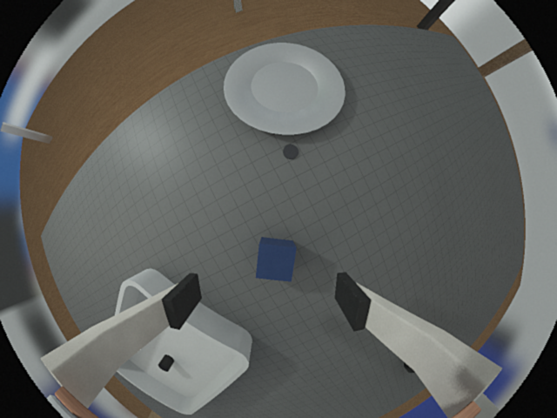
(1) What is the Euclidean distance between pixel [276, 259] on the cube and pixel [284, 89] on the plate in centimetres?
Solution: 20.8
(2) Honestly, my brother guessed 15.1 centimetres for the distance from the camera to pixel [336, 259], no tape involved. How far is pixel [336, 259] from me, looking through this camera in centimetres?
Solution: 22
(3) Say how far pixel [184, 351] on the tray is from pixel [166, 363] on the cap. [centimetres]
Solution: 4.7
